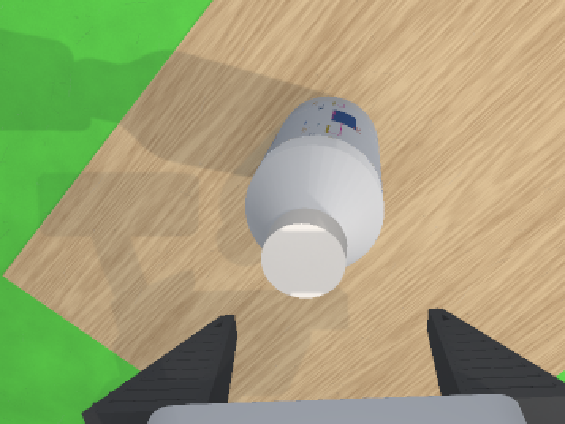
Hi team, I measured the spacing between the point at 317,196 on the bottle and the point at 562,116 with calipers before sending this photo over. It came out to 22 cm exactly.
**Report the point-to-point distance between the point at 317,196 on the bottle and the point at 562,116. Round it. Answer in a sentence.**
The direct distance between the point at 317,196 on the bottle and the point at 562,116 works out to 22 cm.

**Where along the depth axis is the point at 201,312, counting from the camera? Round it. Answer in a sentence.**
Measured from the camera, the point at 201,312 is 46 cm away.

